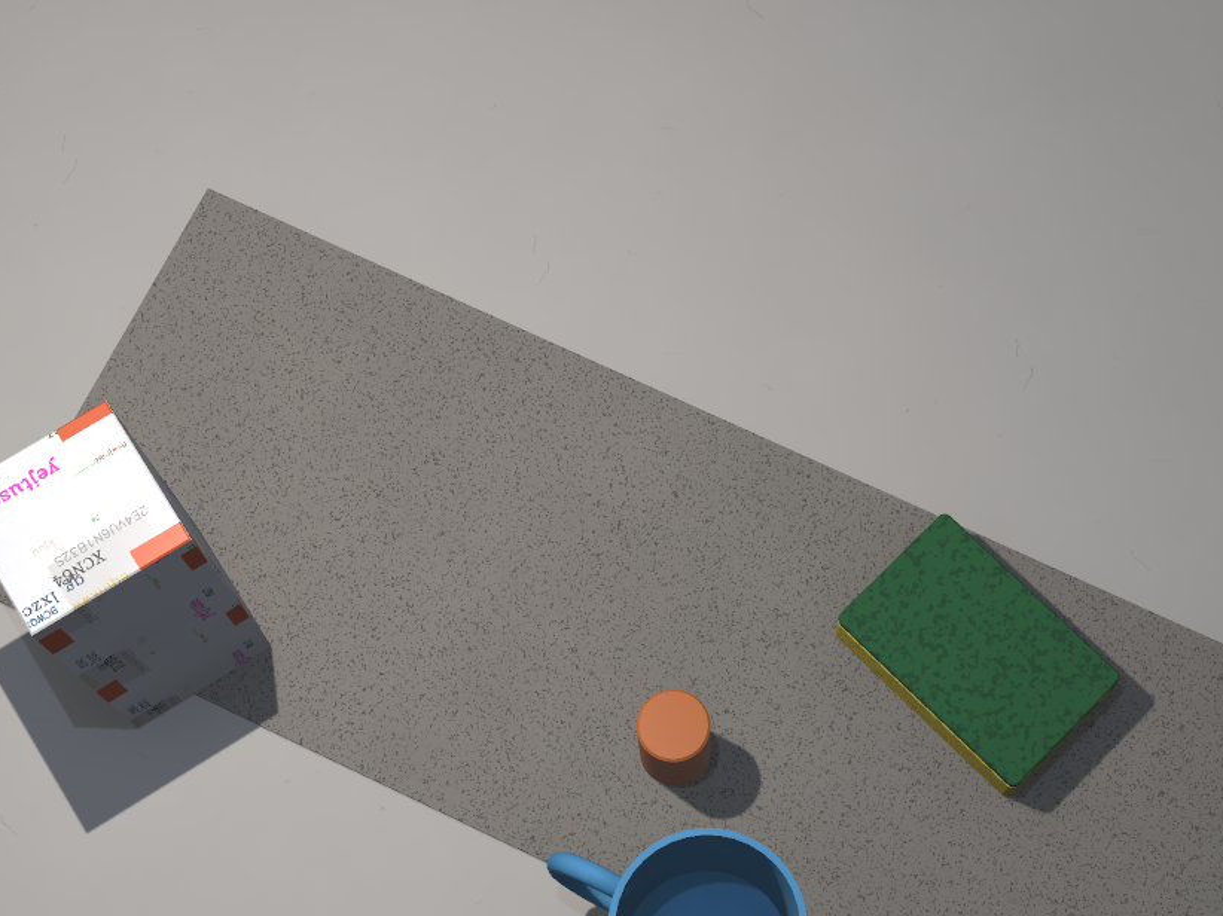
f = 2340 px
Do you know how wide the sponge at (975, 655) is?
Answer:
78 mm
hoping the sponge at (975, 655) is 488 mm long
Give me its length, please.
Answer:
114 mm
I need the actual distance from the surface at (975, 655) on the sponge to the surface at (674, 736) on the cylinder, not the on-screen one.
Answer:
148 mm
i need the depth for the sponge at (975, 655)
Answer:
1080 mm
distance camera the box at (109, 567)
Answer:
933 mm
